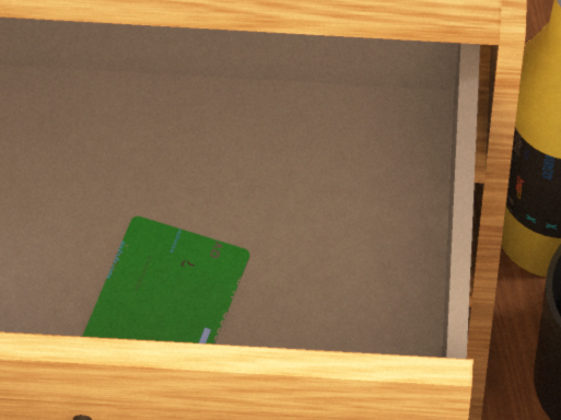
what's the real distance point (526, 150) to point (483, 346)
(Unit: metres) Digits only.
0.1
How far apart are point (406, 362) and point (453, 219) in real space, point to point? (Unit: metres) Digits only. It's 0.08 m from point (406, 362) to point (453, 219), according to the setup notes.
0.08
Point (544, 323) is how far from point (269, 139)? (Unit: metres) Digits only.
0.22
